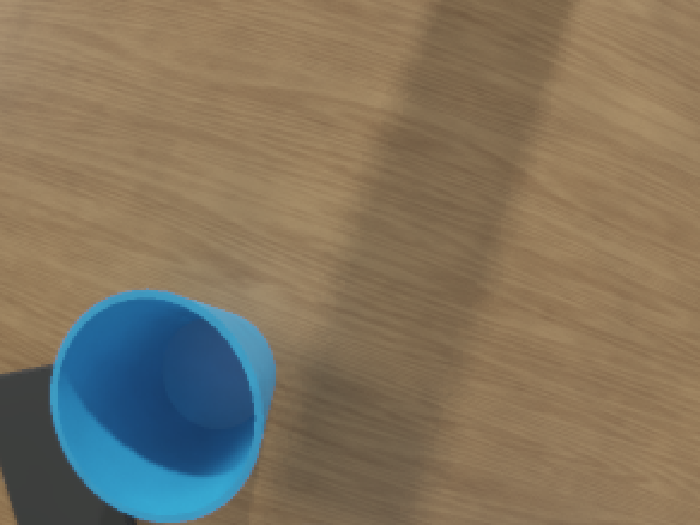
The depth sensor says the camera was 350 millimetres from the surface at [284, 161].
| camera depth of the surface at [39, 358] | 364 millimetres |
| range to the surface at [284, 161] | 350 millimetres |
